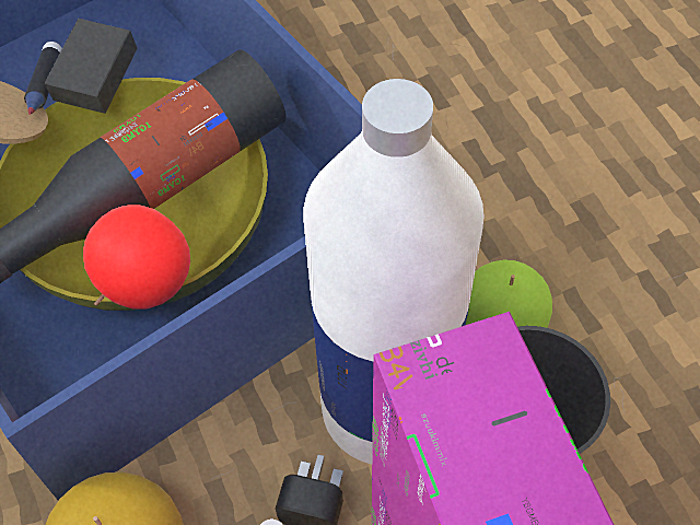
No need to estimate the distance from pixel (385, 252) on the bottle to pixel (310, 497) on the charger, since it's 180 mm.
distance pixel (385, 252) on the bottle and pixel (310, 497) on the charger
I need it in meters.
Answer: 0.18 metres
